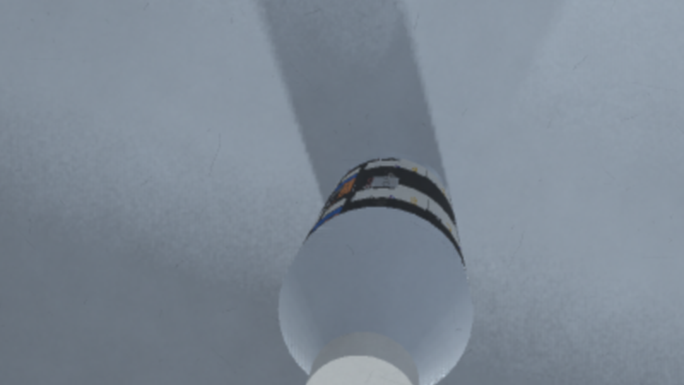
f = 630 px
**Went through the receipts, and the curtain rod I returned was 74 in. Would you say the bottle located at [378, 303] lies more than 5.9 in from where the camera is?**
Yes.

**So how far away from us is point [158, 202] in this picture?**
13.8 in.

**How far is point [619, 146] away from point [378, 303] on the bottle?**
7.7 in.

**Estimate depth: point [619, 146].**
12.3 in.

